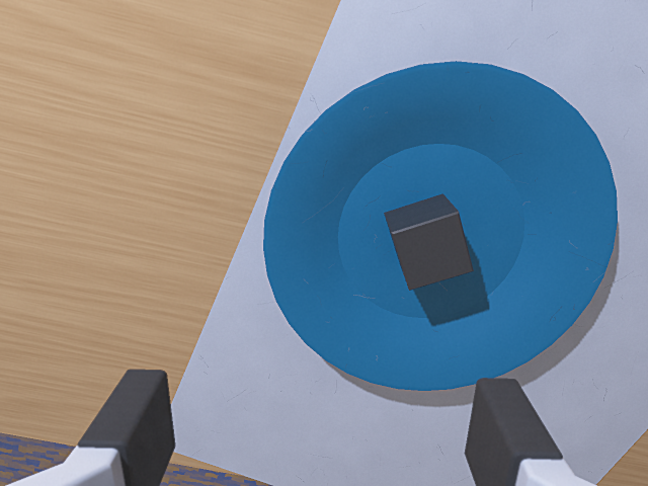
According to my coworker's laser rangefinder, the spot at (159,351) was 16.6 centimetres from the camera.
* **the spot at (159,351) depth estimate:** 16.6 centimetres
